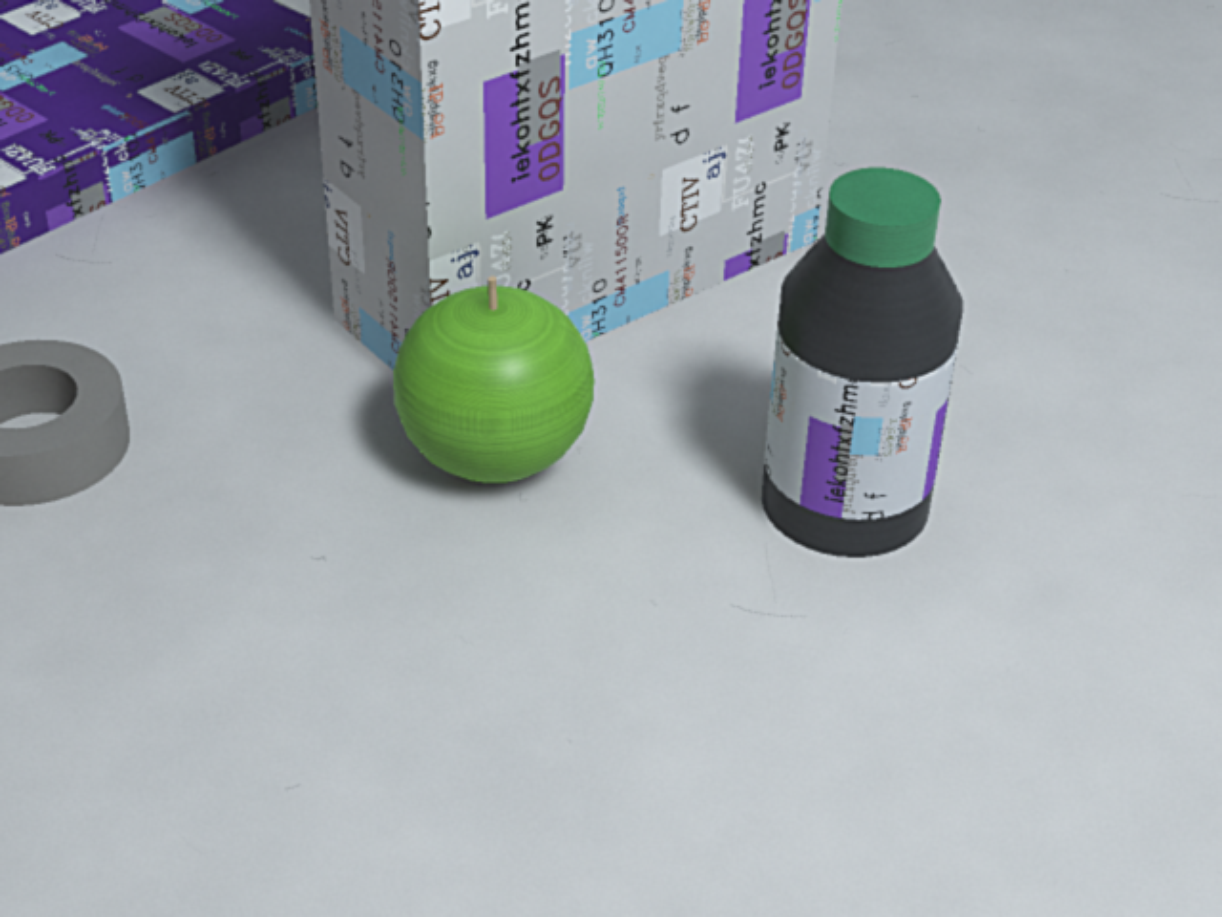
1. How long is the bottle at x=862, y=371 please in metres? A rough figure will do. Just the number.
0.11
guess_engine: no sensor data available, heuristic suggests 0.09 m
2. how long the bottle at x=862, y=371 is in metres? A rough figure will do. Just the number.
0.11
